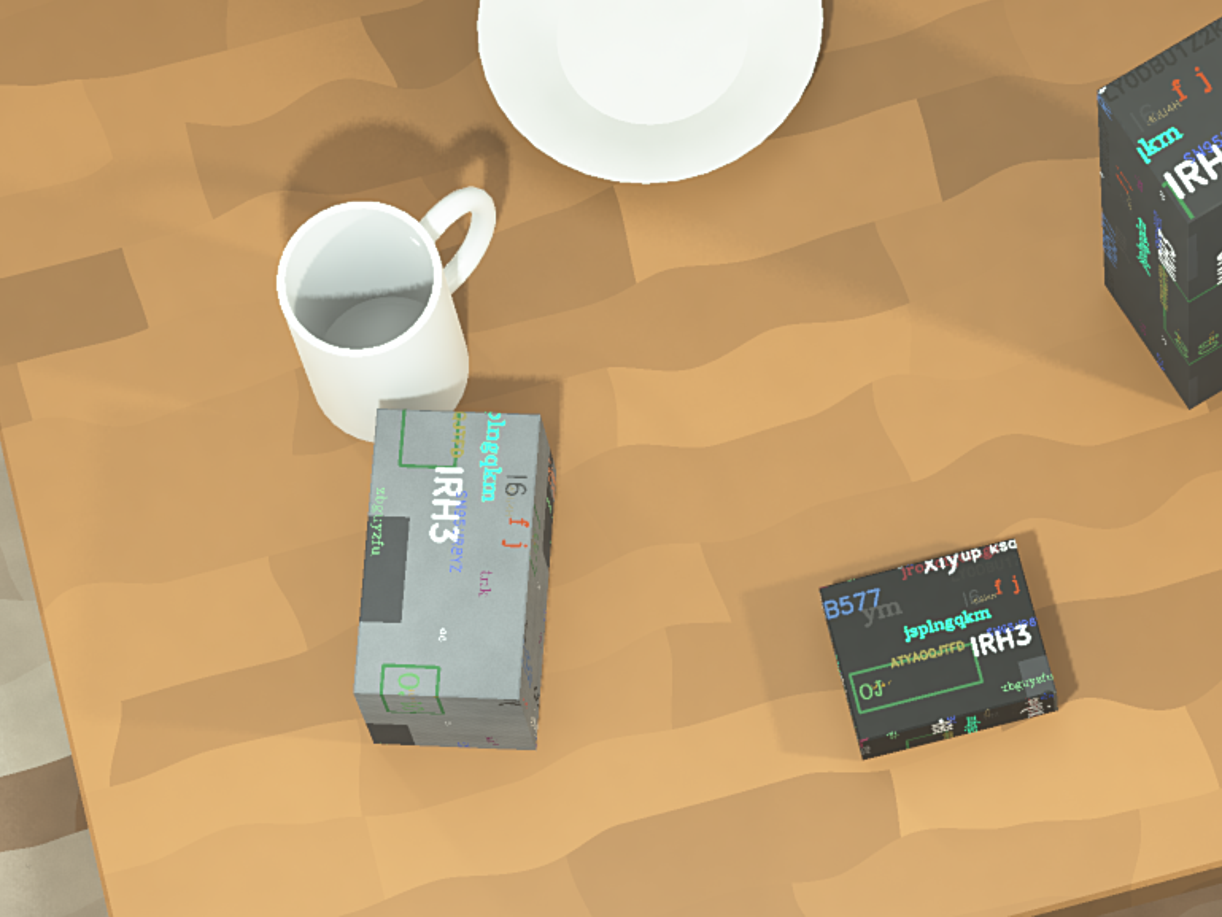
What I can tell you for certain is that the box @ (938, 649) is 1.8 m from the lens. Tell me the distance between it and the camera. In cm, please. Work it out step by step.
Depth = 180.0 cm (as stated)
No estimate is needed, so the answer is 180.0 cm.
